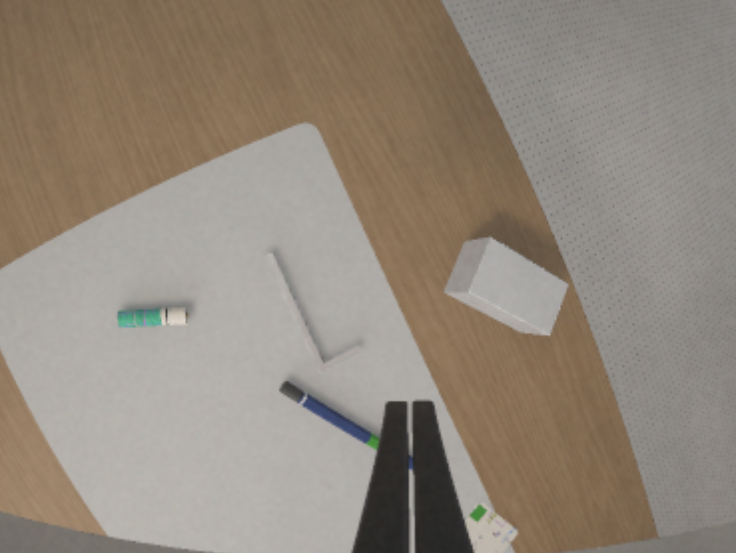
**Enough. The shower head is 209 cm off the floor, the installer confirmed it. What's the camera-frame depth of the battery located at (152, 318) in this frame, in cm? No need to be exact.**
approx. 29 cm

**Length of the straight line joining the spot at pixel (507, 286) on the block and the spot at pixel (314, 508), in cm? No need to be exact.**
approx. 20 cm

